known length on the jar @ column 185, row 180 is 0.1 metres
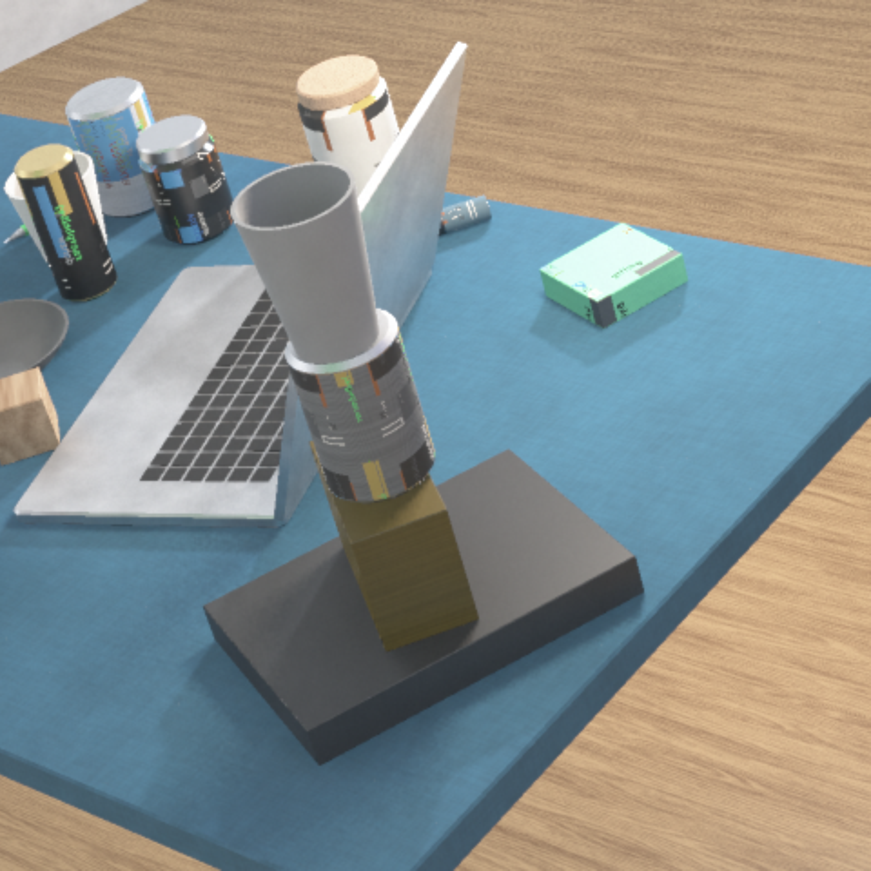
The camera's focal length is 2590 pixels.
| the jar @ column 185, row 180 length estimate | 0.1 metres |
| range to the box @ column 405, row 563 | 1.5 metres |
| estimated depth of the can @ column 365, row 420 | 1.4 metres |
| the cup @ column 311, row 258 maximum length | 0.1 metres |
